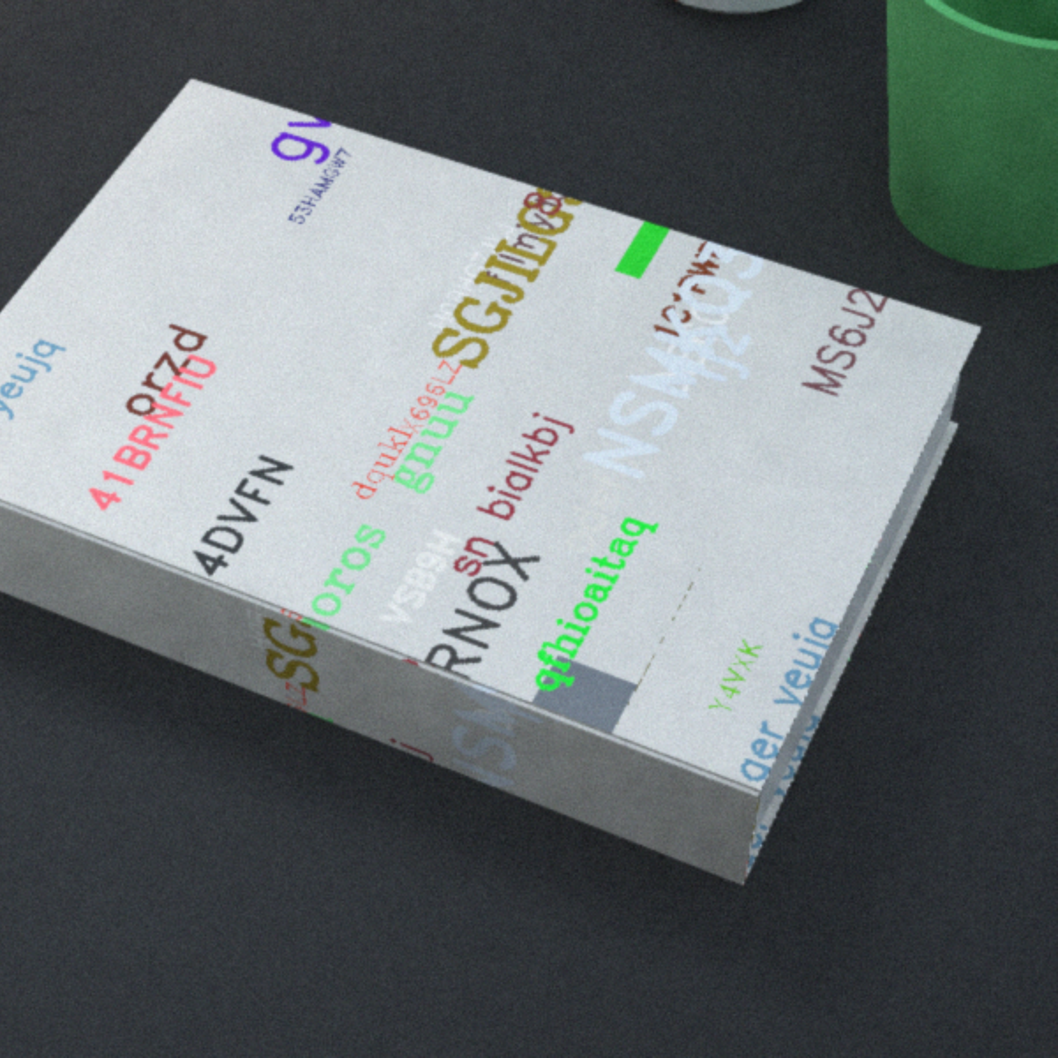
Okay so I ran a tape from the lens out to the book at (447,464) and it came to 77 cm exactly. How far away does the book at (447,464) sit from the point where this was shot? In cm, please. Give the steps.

Depth = 77.0 cm (from the question)
So the depth is 77.0 cm.
